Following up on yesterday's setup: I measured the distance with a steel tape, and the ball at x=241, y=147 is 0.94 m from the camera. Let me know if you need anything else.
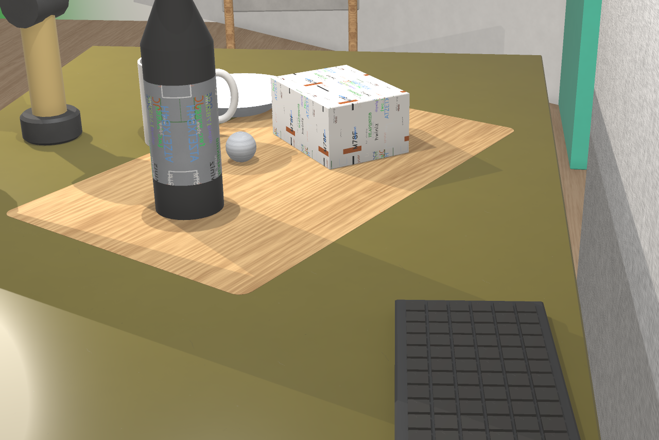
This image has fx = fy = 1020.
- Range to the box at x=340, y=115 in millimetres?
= 921
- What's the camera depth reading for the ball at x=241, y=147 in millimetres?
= 940
